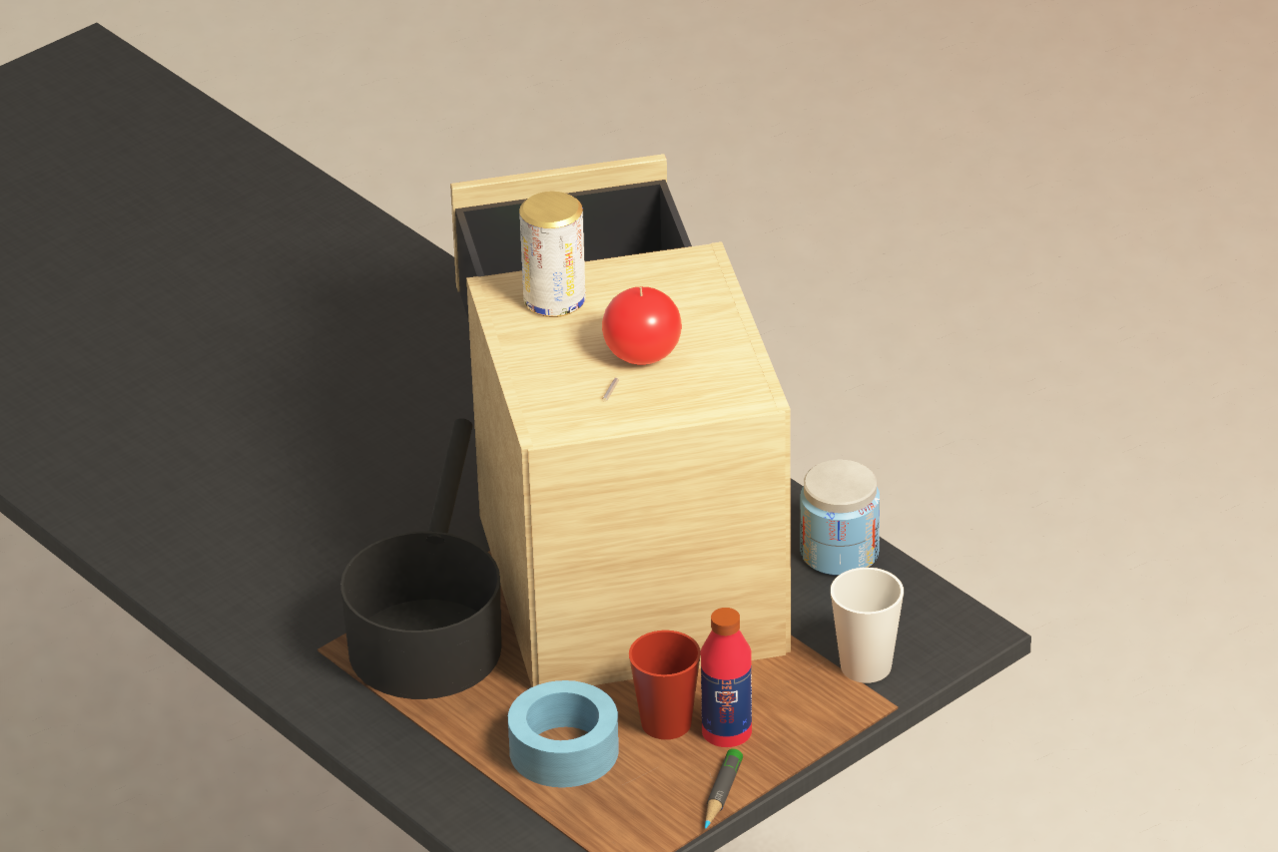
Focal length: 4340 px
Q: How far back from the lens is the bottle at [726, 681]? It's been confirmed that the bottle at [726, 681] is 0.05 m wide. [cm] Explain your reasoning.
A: Physical size = 5.0 cm (as stated)
Edge pixels: (701, 677), (751, 677)
Size in the image = 751 - 701 = 50 px
Distance from the camera = focal length * physical size / size in the image = 4340 * 5.0 / 50 = 434.0 cm
